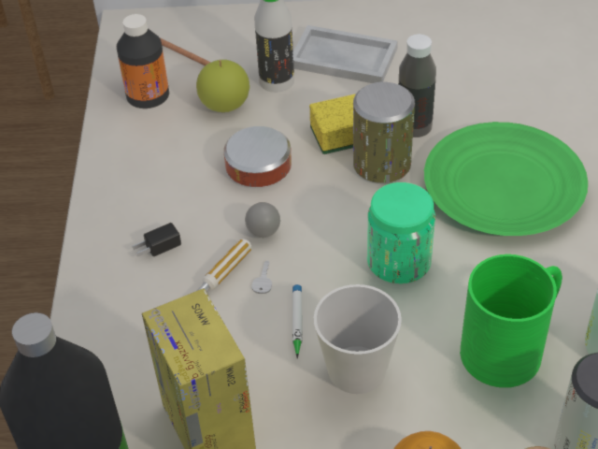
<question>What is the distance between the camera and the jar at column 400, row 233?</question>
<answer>Roughly 1161 mm</answer>
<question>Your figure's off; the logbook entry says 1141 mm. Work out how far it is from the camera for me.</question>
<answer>1141 mm</answer>
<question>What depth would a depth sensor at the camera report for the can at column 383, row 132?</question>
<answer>Roughly 1248 mm</answer>
